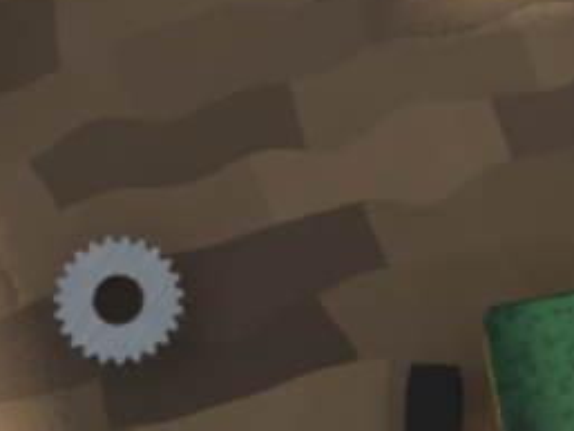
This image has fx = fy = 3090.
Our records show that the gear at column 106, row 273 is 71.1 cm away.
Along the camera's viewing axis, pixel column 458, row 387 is 70.4 cm out.
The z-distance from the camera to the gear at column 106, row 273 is 71.1 cm.
